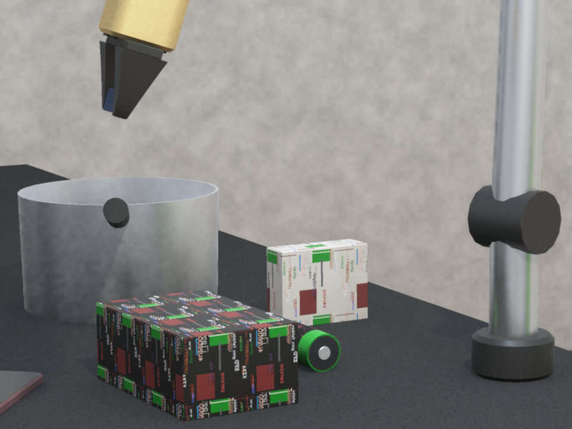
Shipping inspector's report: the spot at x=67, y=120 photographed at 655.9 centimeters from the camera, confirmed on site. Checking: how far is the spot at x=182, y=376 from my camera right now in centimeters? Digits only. 185.3
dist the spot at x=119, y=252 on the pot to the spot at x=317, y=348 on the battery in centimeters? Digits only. 37.6
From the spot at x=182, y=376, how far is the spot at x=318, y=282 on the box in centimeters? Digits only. 48
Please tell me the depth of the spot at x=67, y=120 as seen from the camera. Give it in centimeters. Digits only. 655.9
